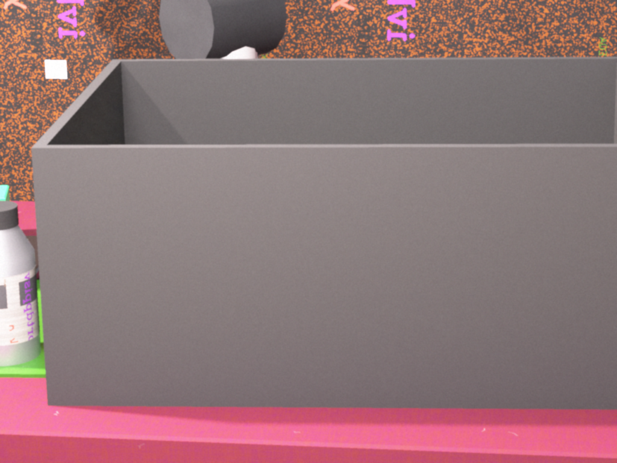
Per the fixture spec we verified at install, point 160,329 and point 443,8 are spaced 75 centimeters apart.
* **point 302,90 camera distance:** 130.1 centimeters
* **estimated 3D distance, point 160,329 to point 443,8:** 75 centimeters
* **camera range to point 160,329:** 105.1 centimeters
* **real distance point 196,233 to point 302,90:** 29.7 centimeters
